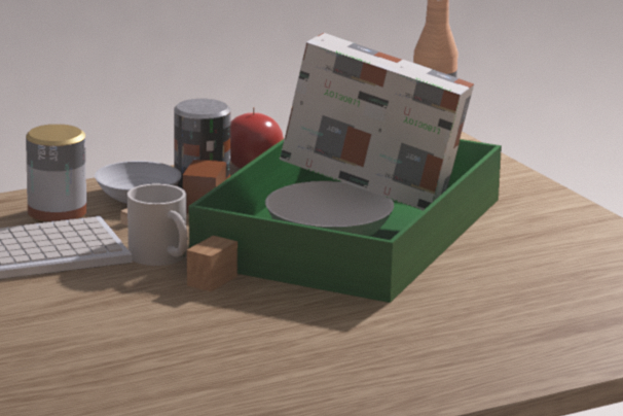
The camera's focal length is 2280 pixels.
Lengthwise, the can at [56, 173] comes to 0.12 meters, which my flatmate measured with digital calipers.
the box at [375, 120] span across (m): 0.21
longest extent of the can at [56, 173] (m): 0.12
